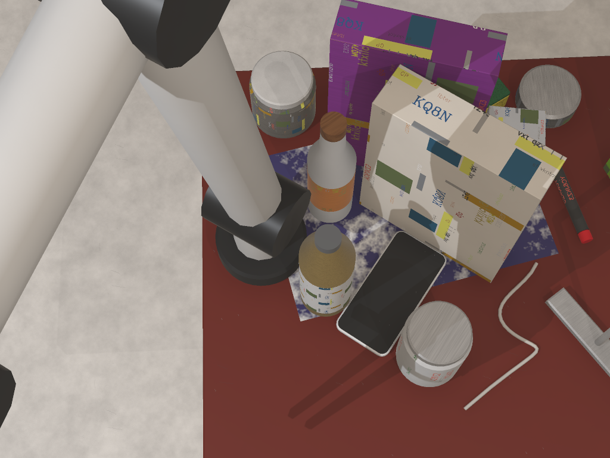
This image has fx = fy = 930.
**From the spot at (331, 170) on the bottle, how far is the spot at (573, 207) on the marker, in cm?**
35.3 cm

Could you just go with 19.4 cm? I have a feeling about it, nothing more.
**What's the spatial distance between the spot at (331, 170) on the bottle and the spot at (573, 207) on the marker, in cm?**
35.3 cm

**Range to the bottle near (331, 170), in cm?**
109.8 cm

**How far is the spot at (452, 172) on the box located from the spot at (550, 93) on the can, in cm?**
33.5 cm

